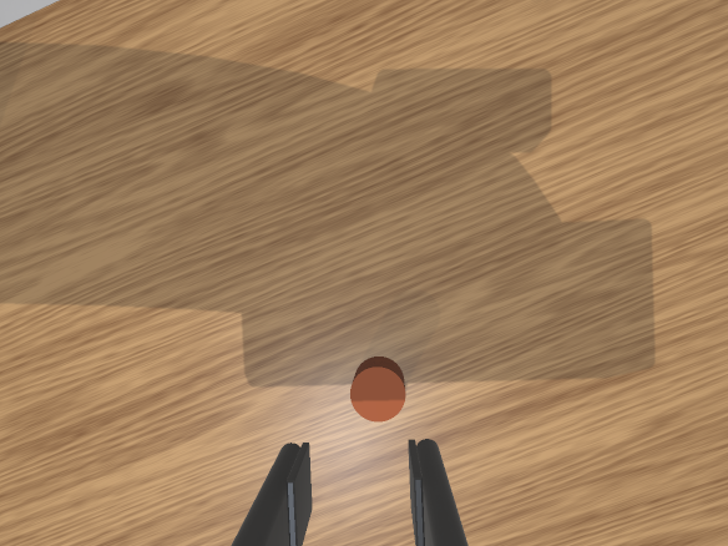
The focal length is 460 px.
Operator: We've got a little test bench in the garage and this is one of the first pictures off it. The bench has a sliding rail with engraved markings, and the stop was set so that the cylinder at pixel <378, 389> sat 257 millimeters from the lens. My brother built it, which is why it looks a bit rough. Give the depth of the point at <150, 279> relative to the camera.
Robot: 292 millimeters.
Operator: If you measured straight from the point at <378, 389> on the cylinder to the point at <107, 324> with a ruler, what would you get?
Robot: 177 millimeters.
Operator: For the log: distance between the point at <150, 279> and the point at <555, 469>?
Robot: 275 millimeters.
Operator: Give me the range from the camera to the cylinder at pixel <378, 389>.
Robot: 257 millimeters.
